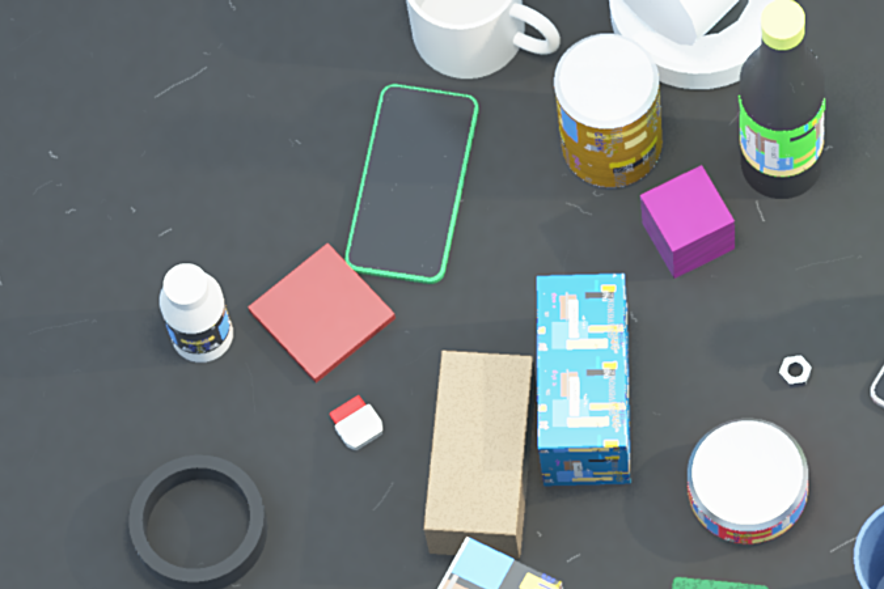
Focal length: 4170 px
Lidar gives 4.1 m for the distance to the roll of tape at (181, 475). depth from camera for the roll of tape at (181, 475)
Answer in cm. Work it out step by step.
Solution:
Distance = 410.0 cm, as given
No estimate is needed, so the answer is 410.0 cm.
